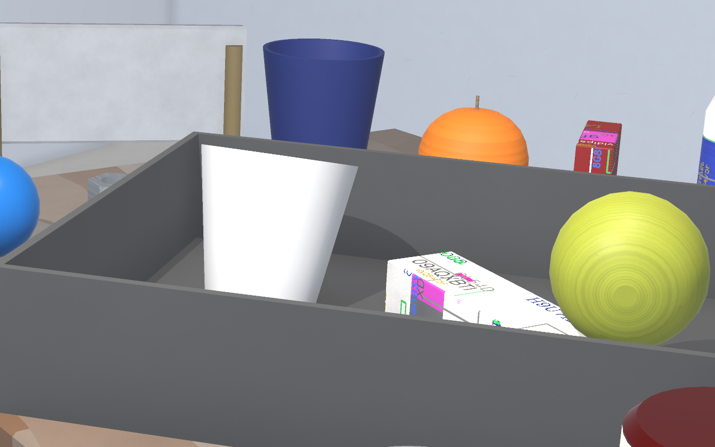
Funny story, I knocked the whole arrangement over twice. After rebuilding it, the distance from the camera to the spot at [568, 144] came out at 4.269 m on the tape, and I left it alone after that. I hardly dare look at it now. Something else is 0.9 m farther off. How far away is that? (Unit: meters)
5.169 m

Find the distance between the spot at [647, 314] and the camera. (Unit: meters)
around 0.653 m

